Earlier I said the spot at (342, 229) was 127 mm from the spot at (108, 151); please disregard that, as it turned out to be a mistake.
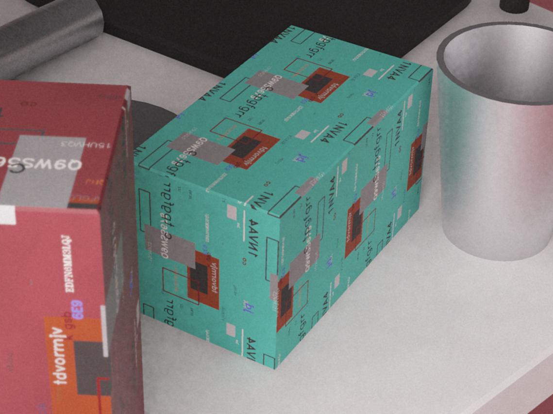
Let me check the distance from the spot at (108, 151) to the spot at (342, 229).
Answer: Approximately 203 mm.
